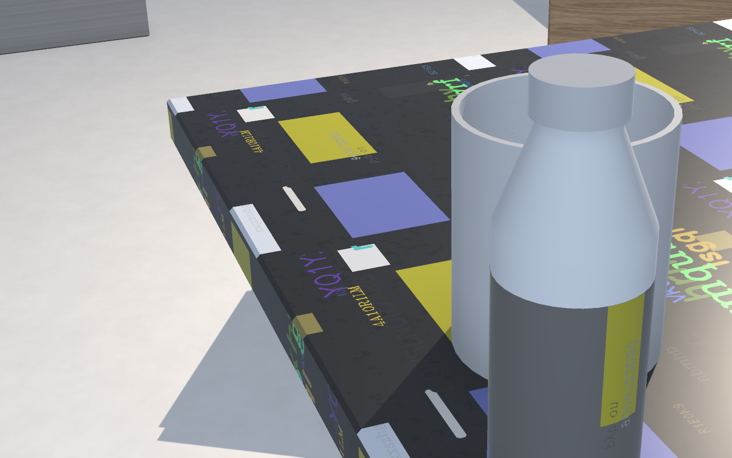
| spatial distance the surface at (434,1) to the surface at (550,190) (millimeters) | 3199 |
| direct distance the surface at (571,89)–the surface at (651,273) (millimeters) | 64 |
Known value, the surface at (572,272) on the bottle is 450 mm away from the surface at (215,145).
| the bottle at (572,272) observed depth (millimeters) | 368 |
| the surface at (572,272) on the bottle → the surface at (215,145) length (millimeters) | 450 |
